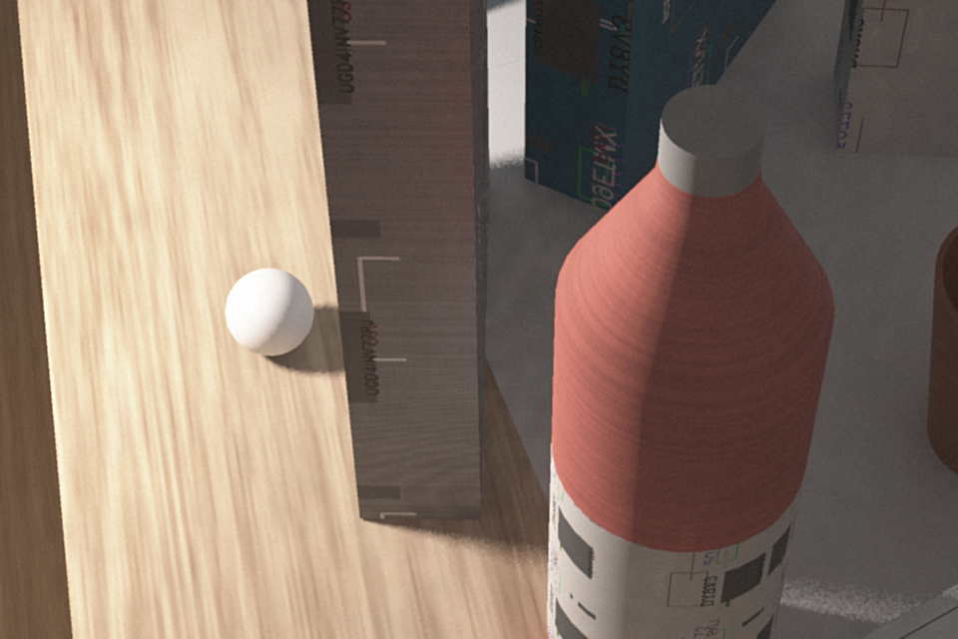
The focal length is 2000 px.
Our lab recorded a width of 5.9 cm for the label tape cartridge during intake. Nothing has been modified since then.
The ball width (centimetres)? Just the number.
3.9

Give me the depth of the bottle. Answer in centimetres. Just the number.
60.2

